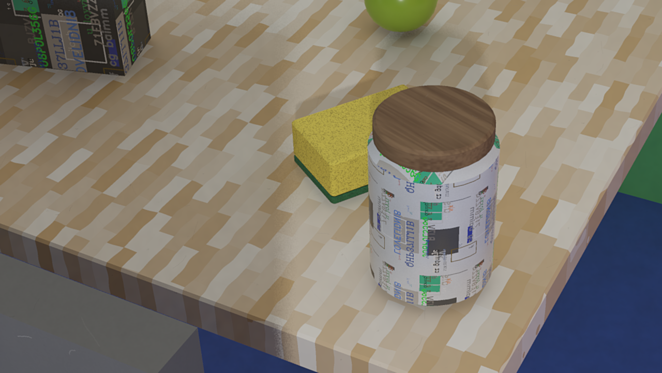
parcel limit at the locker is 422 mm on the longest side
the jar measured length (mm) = 138
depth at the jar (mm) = 684
